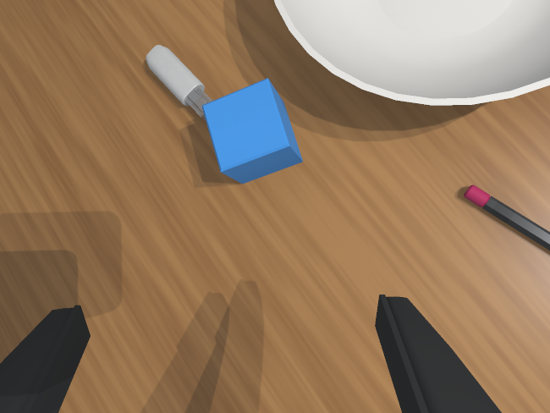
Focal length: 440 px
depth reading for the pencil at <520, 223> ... 213 millimeters
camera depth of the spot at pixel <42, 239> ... 288 millimeters
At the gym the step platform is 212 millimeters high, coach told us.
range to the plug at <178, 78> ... 263 millimeters
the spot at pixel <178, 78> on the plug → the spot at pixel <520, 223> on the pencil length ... 201 millimeters
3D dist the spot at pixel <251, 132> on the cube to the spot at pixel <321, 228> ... 66 millimeters
